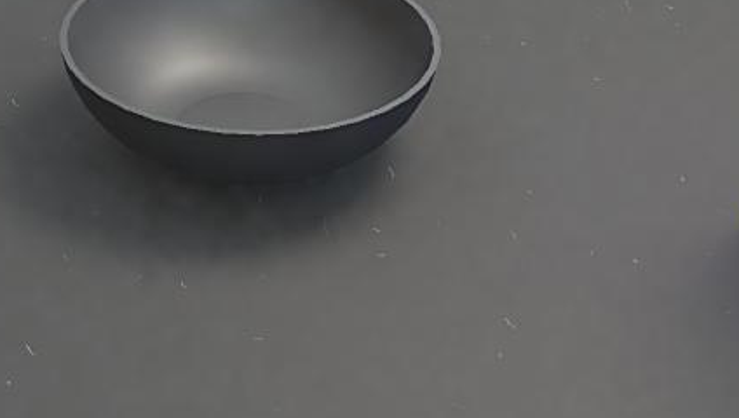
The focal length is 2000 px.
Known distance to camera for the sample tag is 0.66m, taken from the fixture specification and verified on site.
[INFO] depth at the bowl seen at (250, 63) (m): 0.922
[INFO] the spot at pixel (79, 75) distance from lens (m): 0.819
